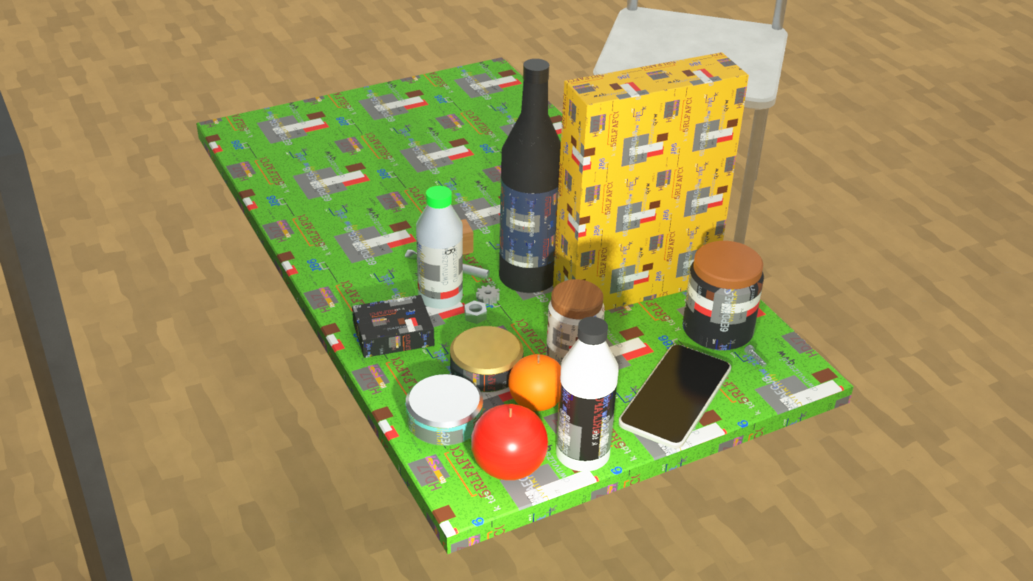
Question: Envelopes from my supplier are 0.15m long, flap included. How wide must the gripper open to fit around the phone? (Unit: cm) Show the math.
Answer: Distance ≈ 141.1 cm
Opposite edges: (648, 378), (703, 413)
Span in pixels = √((703 - 648)² + (413 - 378)²) = 65 px
Focal length ≈ 1240 px
Actual span = distance · span in pixels / focal length = 141.1 · 65 / 1240 = 7.4 cm
